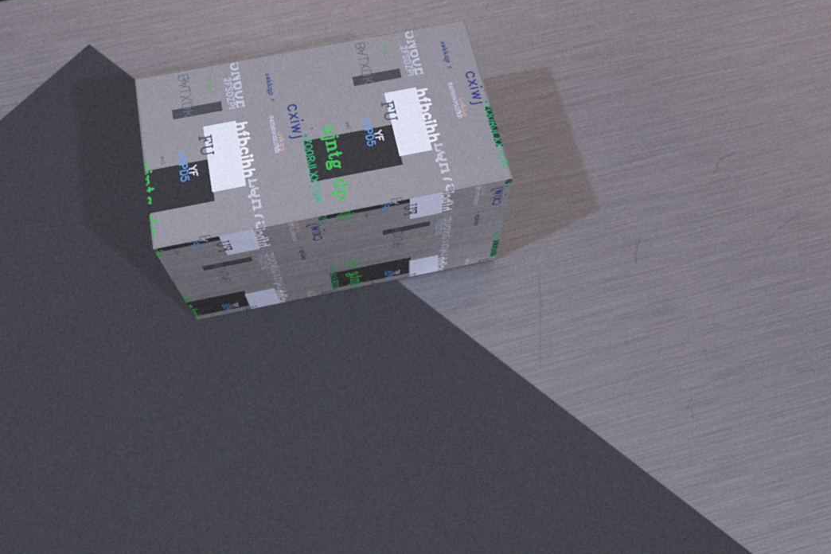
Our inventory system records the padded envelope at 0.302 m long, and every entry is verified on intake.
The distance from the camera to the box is 0.324 m.
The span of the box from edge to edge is 0.123 m.
